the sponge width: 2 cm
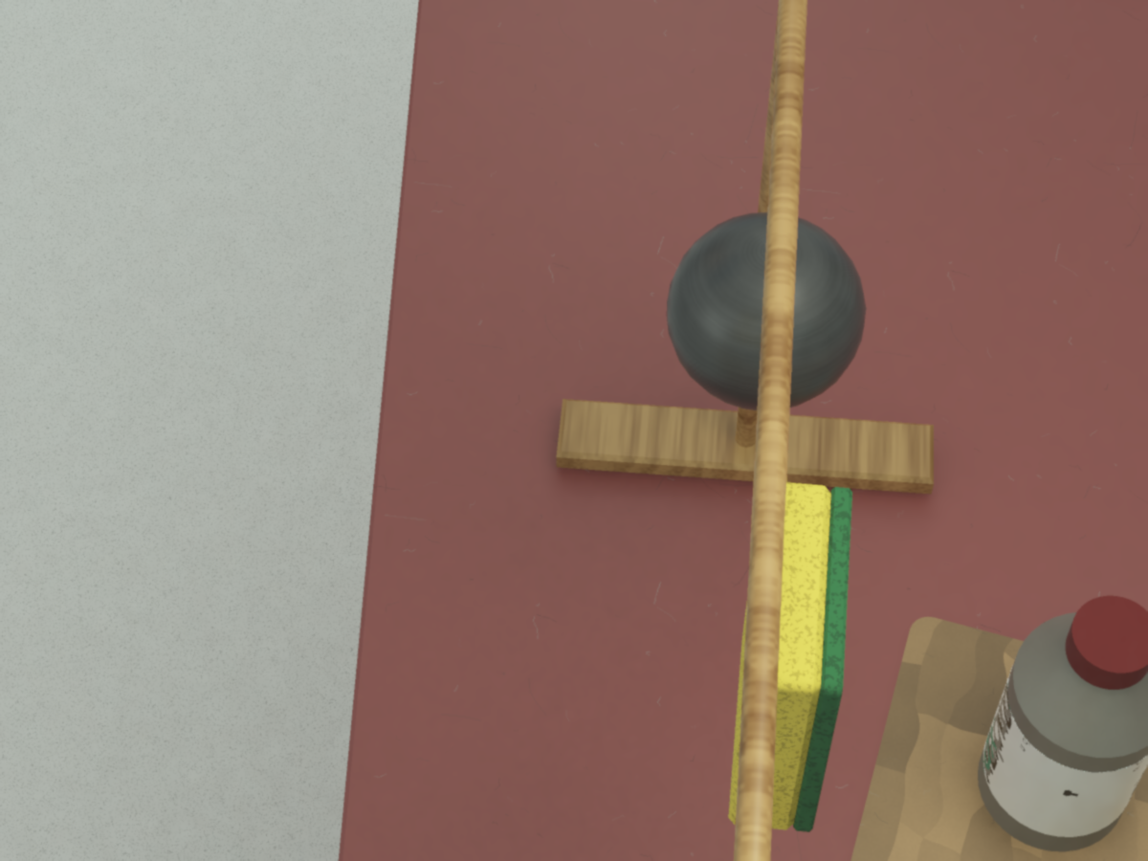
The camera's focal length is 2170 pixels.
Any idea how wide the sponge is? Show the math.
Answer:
Actual size = 2.0 cm (from the question)
No estimate is needed, so the answer is 2.0 cm.
